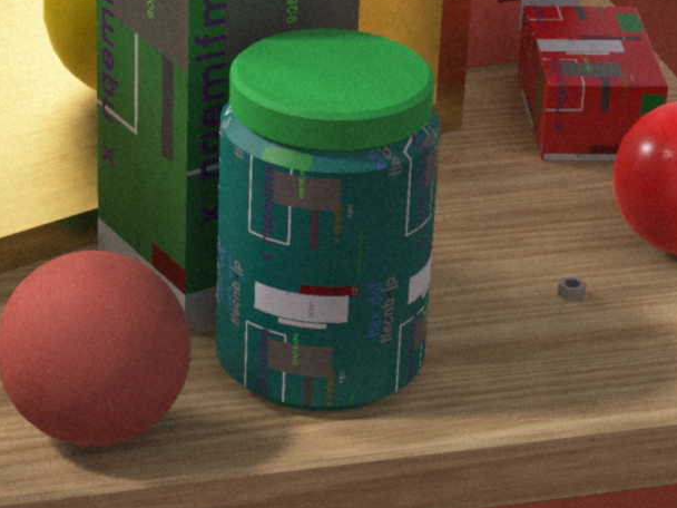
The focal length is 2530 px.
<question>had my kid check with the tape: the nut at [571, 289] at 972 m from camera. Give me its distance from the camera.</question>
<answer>About 972 millimeters, going by the photo. Is 972 m a typo?</answer>
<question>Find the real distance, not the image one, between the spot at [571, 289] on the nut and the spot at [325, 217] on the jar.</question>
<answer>153 millimeters.</answer>
